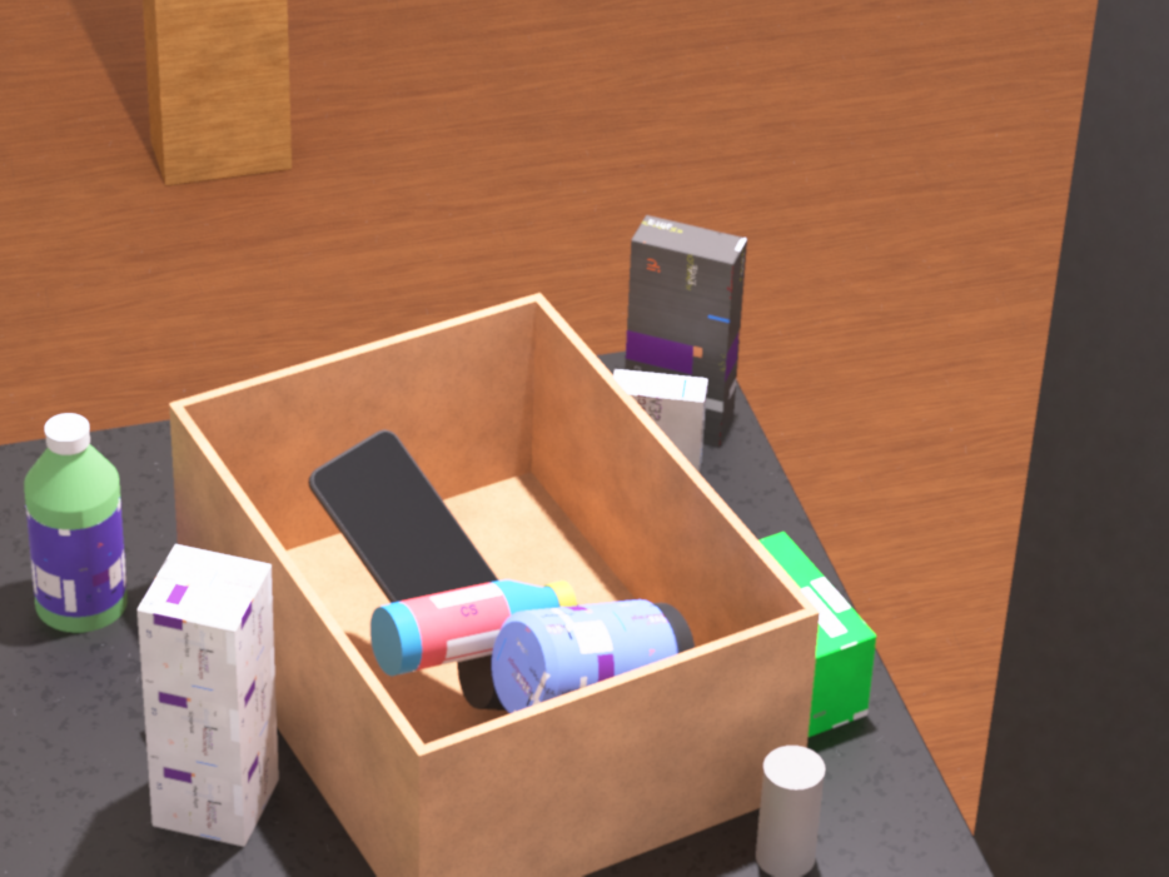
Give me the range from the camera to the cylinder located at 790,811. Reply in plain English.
Looks like 2.21 m.
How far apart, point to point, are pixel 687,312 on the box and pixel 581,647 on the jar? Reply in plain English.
roughly 0.44 m
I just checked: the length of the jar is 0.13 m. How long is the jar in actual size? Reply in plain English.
0.13 m end to end.
